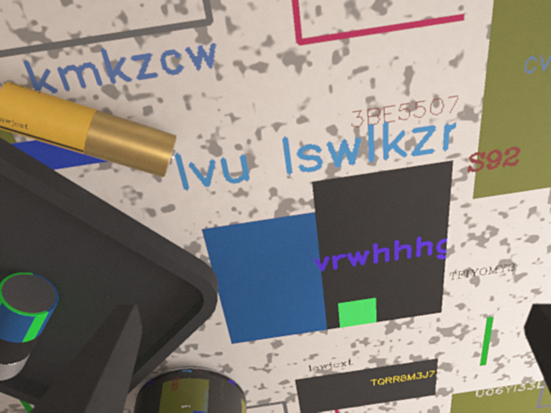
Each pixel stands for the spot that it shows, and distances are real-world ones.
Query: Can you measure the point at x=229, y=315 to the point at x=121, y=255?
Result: It comes to 68mm.
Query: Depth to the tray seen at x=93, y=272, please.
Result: It's 236mm away.
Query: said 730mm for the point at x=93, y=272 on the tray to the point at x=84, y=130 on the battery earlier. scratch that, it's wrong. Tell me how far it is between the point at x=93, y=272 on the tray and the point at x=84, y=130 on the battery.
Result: 83mm or so.
